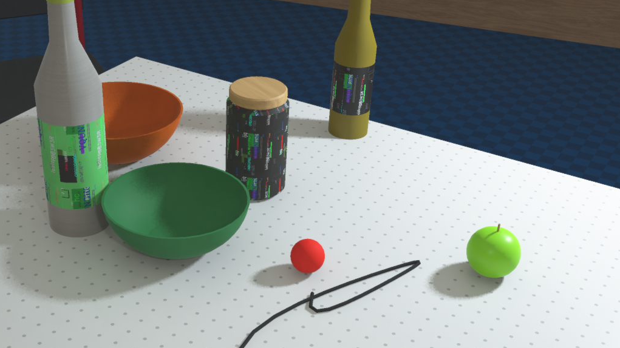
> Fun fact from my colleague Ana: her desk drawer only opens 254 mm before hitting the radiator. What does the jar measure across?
around 77 mm
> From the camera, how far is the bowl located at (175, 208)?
around 1096 mm
